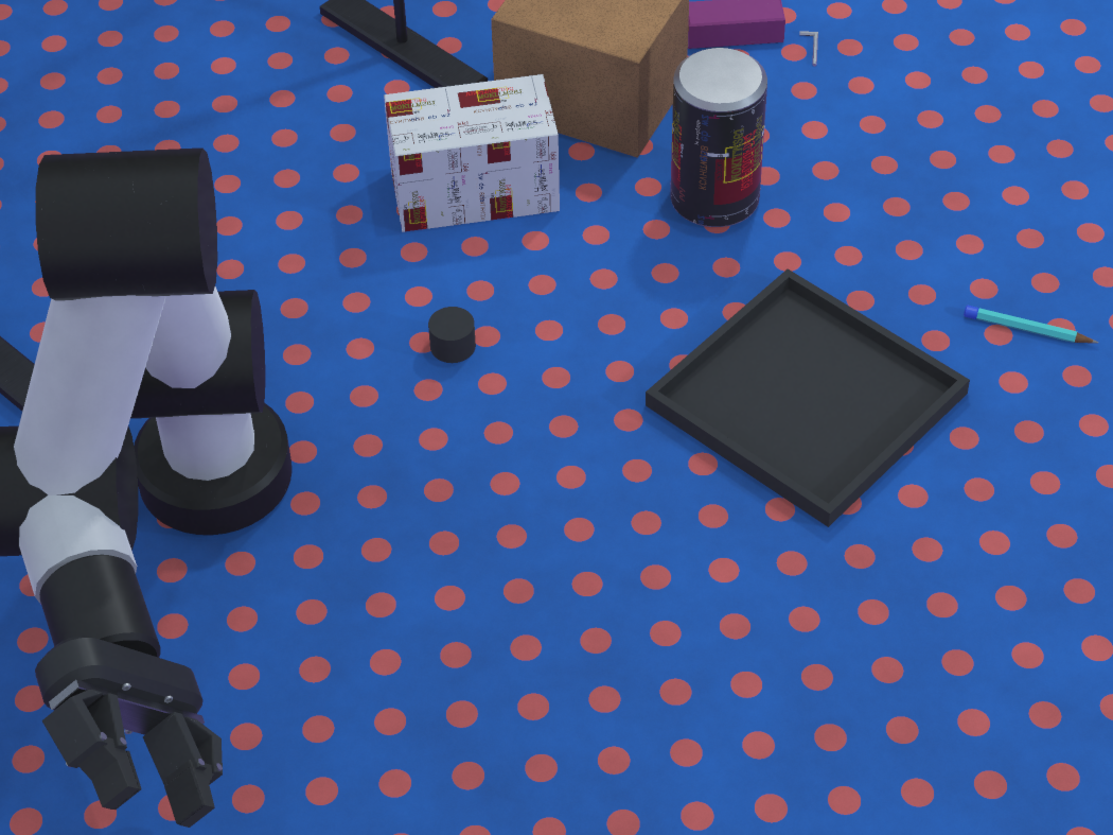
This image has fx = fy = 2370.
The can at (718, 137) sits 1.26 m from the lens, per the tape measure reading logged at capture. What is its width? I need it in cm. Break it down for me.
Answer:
Depth = 126.0 cm, as given
Endpoints: (672, 136), (764, 138)
Span in pixels = √((764 - 672)² + (138 - 136)²) = 92 px
Physical span = depth · span in pixels / focal length = 126.0 · 92 / 2370 = 4.9 cm
